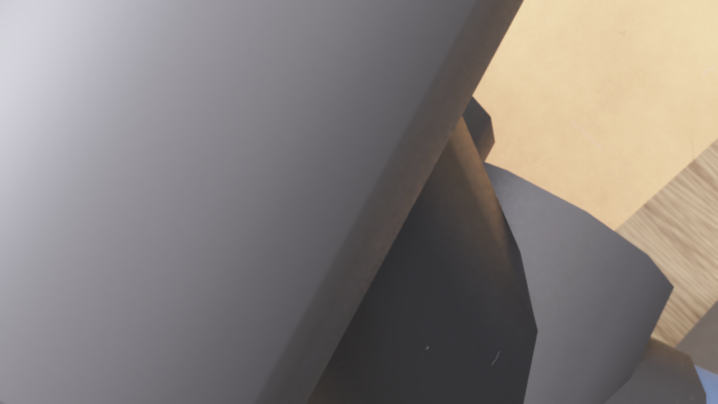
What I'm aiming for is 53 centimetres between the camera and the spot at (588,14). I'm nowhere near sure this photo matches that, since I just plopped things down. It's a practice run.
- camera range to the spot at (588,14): 45 centimetres
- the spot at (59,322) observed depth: 10 centimetres
